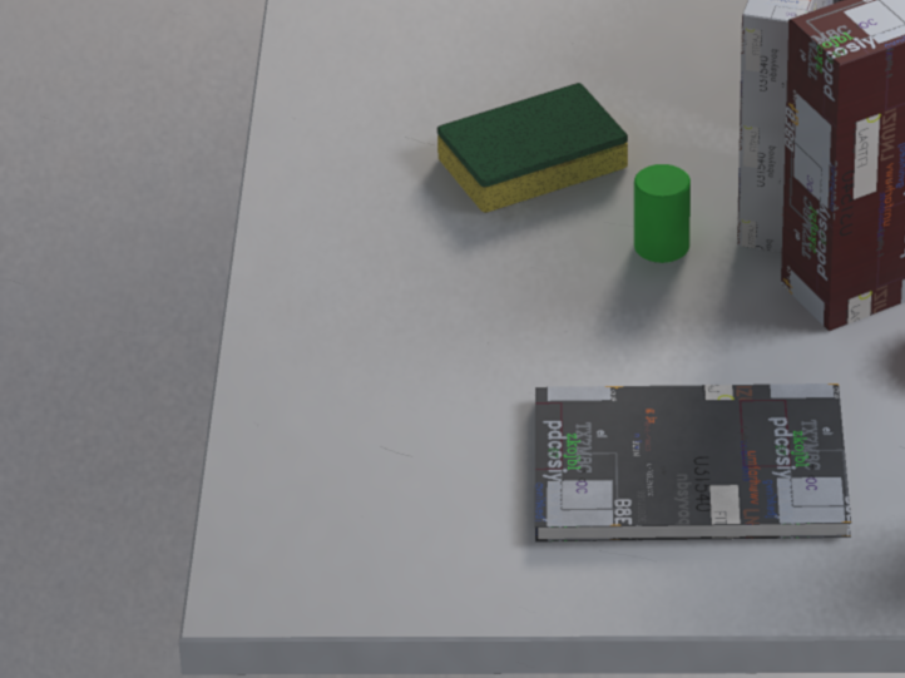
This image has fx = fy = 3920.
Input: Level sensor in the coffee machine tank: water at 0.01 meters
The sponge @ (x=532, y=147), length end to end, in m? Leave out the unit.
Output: 0.12
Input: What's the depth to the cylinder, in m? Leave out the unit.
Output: 2.53
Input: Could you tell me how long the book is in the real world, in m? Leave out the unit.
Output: 0.19
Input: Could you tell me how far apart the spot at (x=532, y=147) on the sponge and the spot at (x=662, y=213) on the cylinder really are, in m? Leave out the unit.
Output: 0.13
